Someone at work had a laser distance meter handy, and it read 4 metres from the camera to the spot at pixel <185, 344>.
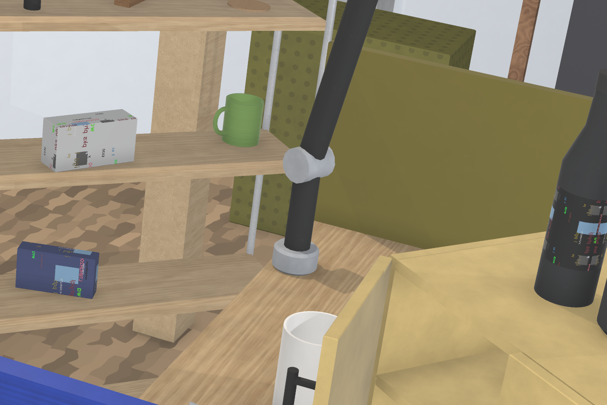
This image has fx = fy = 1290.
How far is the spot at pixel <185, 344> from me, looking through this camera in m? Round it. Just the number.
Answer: 4
